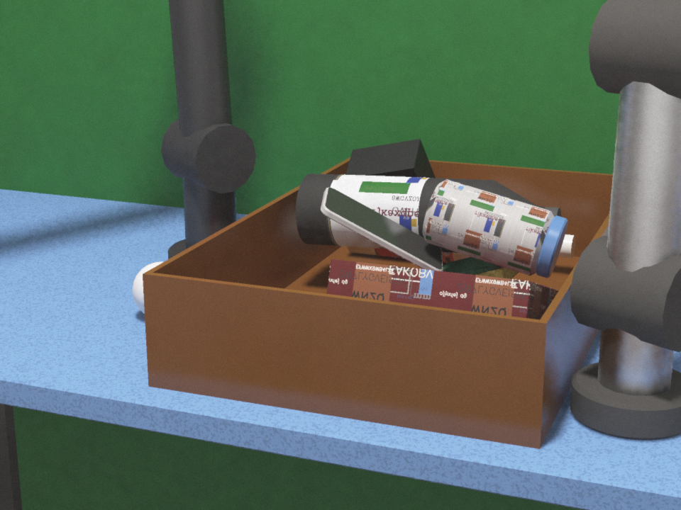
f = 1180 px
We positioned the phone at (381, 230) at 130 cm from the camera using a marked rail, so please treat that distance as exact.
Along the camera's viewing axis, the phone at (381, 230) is 130 cm out.
